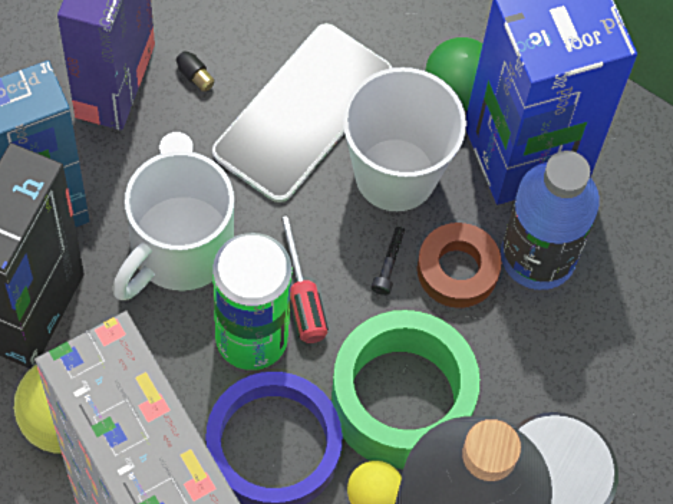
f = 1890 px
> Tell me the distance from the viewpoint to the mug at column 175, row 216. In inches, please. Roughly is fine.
56 inches.
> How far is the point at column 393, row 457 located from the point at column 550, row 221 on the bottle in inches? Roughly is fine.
My estimate is 8 inches.
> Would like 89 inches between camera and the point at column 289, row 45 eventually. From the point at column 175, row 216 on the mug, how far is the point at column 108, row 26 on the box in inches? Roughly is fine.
That's roughly 7 inches.
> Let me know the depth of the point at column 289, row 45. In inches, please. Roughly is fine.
Roughly 59 inches.
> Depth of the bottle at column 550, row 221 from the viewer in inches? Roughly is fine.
It's about 52 inches away.
